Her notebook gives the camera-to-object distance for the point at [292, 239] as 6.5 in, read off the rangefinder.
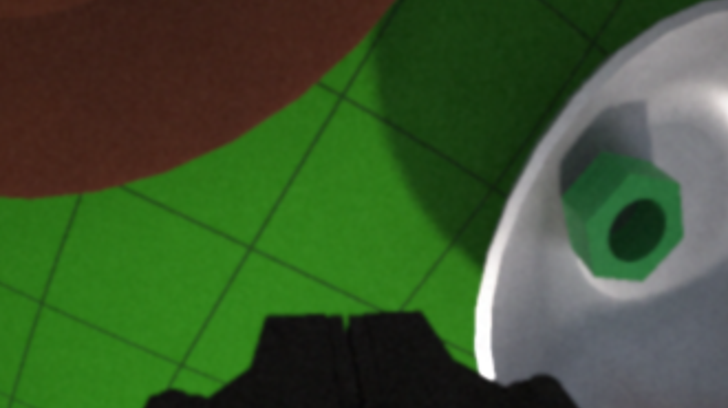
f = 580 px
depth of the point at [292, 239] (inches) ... 6.5
